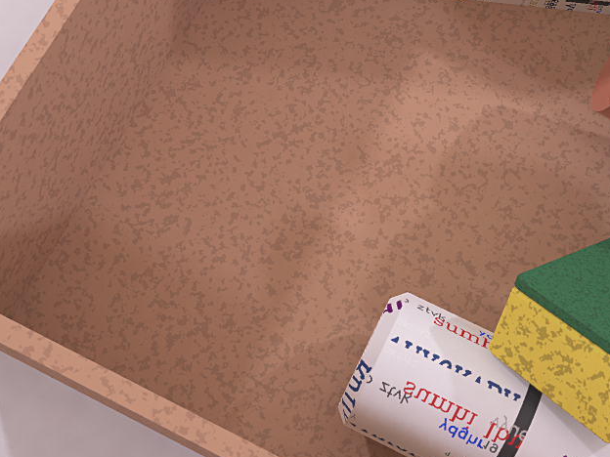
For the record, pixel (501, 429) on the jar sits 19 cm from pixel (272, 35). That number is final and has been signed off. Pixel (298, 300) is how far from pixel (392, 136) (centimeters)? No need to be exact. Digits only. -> 8
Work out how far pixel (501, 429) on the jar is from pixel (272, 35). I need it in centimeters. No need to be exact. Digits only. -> 19
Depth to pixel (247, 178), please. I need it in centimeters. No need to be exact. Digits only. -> 34
